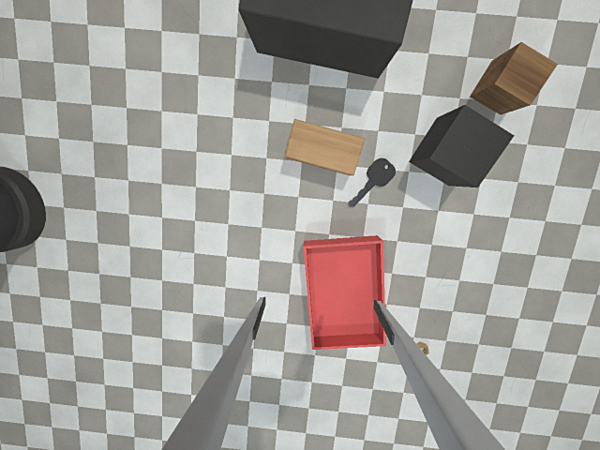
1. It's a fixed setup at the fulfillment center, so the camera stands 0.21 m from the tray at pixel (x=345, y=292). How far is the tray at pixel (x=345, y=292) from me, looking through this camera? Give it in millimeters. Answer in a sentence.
The z-distance from the camera to the tray at pixel (x=345, y=292) is 210 millimeters.
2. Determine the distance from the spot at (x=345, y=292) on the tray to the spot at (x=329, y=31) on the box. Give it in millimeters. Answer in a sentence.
The spot at (x=345, y=292) on the tray and the spot at (x=329, y=31) on the box are 171 millimeters apart.
